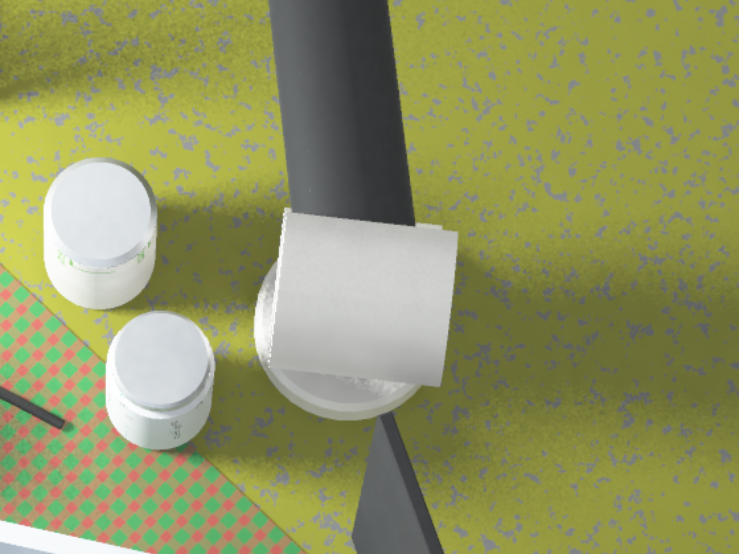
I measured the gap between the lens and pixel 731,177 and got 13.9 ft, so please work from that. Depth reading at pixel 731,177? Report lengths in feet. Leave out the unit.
13.9
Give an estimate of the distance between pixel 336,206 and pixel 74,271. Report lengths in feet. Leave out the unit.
1.3
